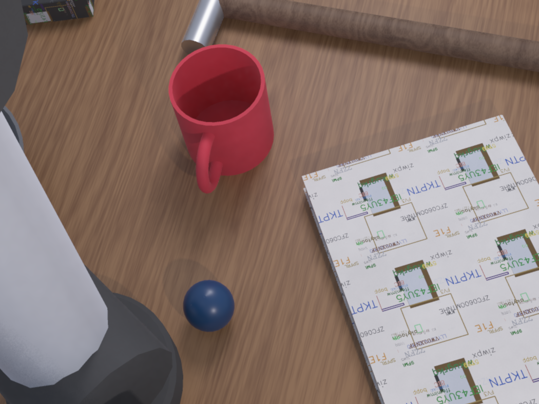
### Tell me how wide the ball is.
3.9 cm

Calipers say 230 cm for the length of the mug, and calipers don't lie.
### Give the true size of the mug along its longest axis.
230 cm can't be right. It looks like about 10.9 cm.

